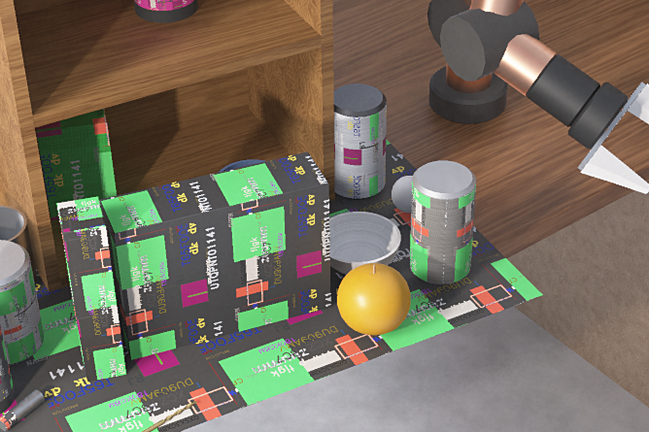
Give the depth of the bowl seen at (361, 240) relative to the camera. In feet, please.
5.1
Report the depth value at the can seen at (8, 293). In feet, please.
4.5
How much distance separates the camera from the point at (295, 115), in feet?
5.3
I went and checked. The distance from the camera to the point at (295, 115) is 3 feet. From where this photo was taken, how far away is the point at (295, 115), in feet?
3
